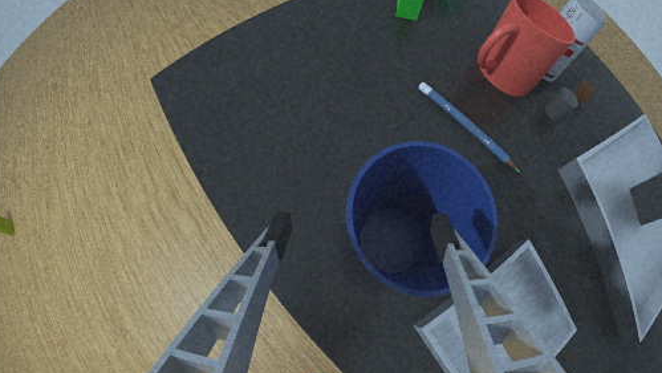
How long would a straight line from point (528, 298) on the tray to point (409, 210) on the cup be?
14.8 cm
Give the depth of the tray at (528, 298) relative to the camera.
20.8 cm
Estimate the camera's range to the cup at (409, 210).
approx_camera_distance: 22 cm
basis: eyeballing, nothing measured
23.1 cm
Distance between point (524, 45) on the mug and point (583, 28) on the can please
9.8 cm
